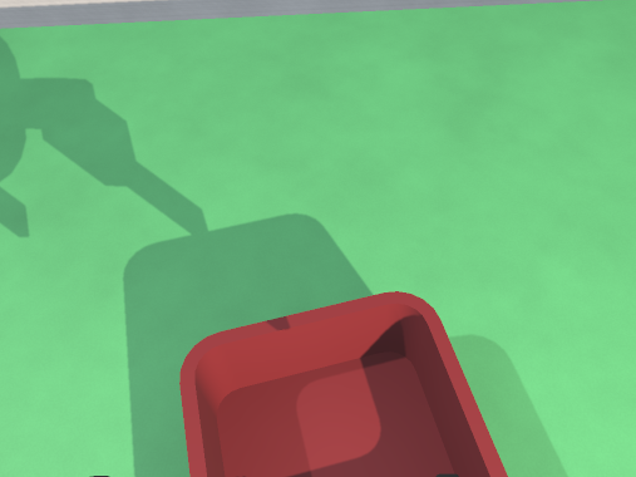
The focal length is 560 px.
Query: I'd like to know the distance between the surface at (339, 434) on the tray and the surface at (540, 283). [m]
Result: Approximately 0.115 m
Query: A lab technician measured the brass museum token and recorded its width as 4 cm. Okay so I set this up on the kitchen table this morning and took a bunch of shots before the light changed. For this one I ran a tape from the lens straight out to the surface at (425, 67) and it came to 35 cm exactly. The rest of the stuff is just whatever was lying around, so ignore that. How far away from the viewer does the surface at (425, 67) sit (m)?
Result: 0.35 m
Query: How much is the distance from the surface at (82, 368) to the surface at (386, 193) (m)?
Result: Approximately 0.165 m
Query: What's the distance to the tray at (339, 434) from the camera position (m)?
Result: Approximately 0.214 m
